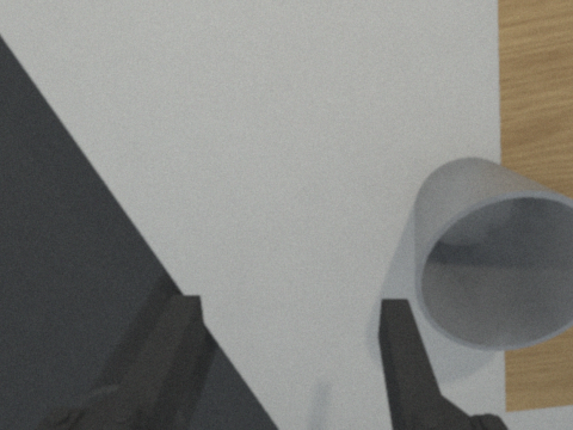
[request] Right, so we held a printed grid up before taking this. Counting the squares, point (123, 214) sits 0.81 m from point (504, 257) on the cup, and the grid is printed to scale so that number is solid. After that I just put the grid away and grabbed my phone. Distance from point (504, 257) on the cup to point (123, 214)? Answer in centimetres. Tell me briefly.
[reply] No need to estimate: it's 81 centimetres.
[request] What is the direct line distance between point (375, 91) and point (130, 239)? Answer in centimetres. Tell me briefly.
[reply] It comes to 80.9 centimetres.
